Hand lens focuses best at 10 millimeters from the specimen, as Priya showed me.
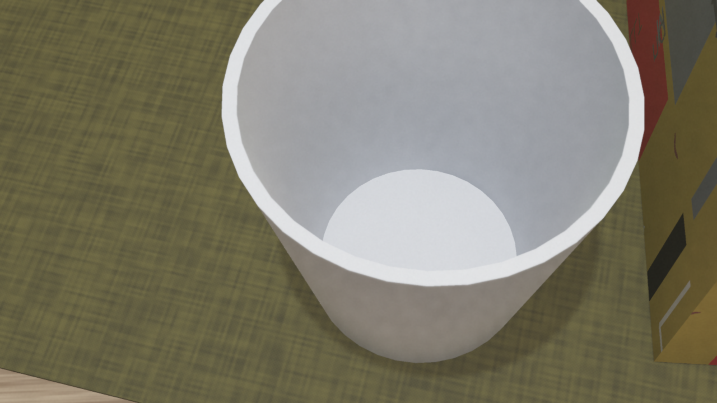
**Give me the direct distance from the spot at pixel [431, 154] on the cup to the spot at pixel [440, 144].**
Approximately 5 millimeters

